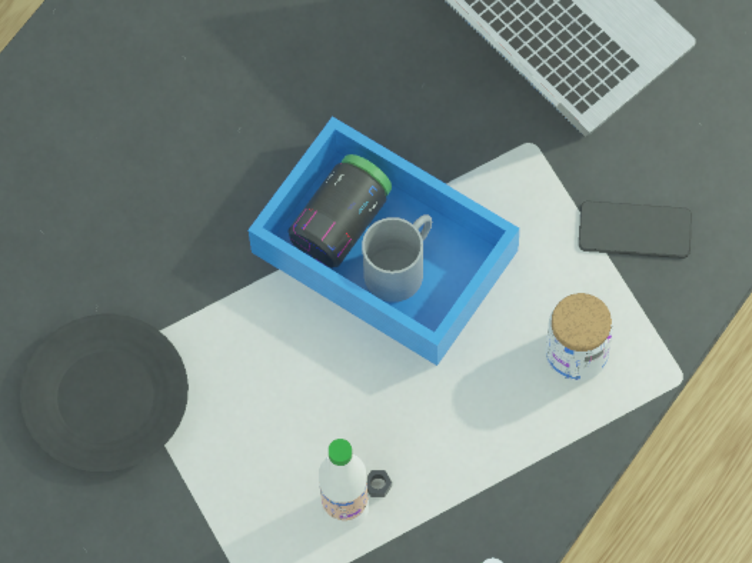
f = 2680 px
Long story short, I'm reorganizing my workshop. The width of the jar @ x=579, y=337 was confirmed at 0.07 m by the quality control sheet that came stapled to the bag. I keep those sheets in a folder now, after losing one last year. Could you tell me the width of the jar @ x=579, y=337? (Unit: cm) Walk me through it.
Actual size = 7.0 cm, as given
No estimate is needed, so the answer is 7.0 cm.
